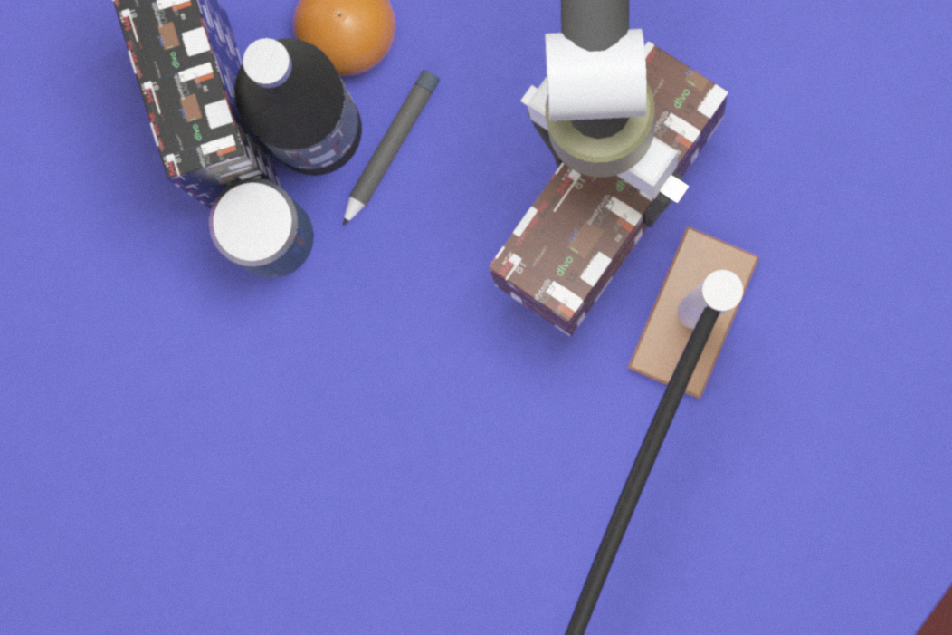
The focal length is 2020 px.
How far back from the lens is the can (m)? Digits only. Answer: 1.5
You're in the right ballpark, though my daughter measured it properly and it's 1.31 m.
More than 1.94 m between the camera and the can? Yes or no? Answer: No.
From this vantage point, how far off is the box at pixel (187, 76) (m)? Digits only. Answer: 1.24
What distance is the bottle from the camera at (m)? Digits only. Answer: 1.23
